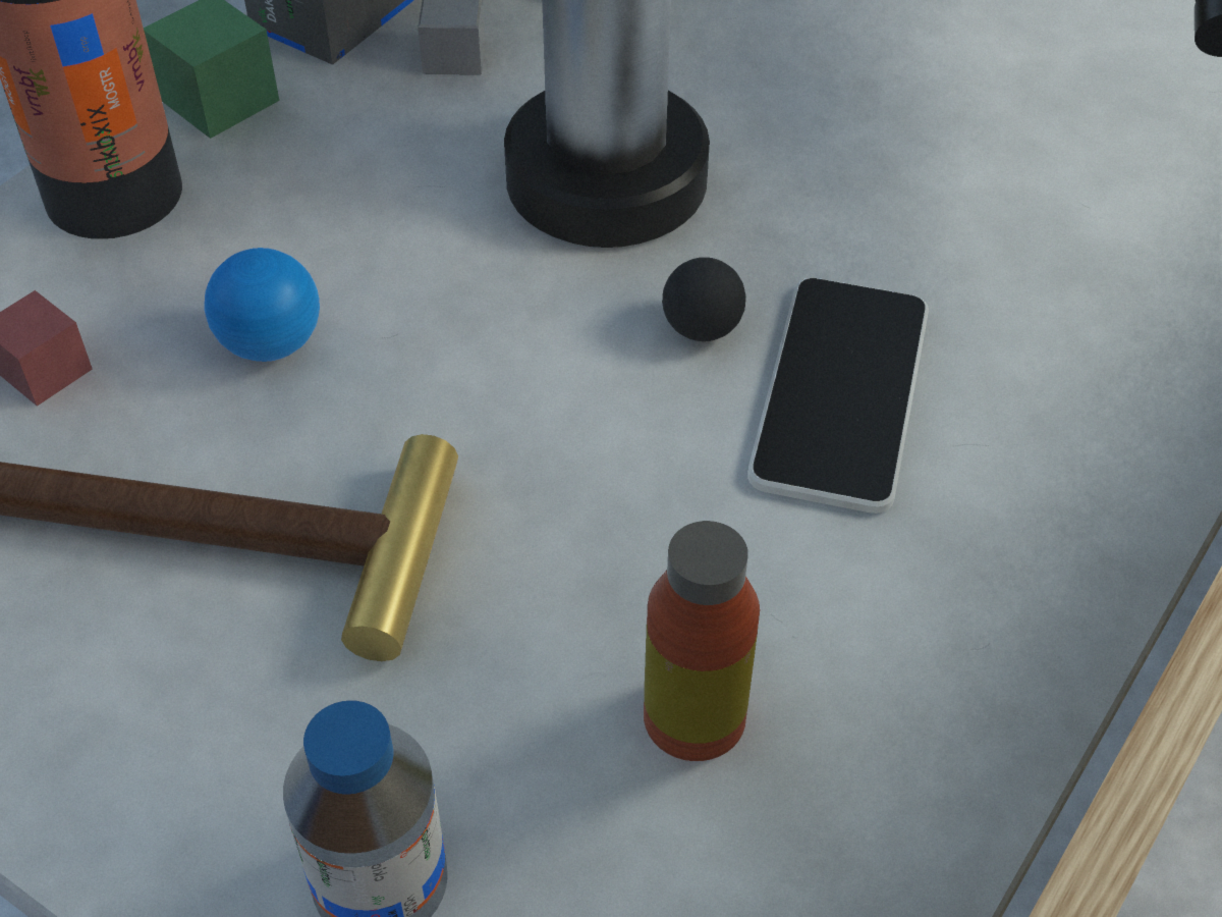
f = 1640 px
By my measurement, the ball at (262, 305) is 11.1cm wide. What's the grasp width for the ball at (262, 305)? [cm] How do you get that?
Real size = 11.1 cm (given)
So the width is 11.1 cm.
